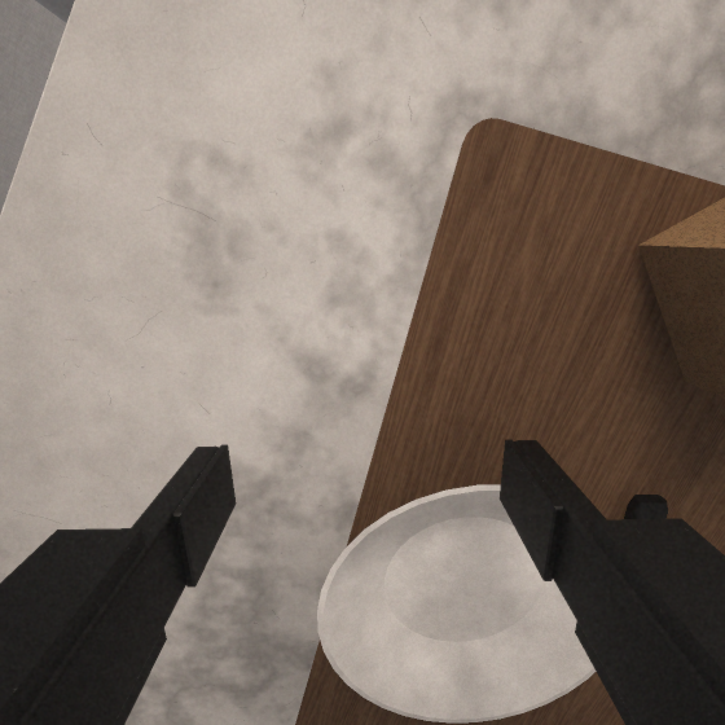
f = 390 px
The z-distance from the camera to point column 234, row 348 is 169 mm.
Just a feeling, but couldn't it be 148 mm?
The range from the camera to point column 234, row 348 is 169 mm.
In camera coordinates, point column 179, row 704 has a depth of 241 mm.
